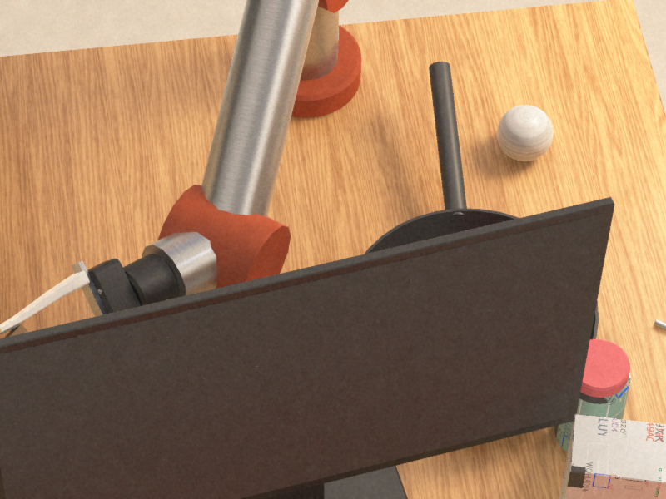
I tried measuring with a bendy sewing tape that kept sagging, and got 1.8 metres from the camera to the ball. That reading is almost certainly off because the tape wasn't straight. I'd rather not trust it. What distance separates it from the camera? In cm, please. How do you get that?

True size ≈ 5.6 cm
Edge pixels: (497, 133), (553, 133)
Apparent size = 553 - 497 = 56 px
Focal length ≈ 2400 px
Depth = focal length · true size / apparent size = 2400 · 5.6 / 56 = 240.0 cm
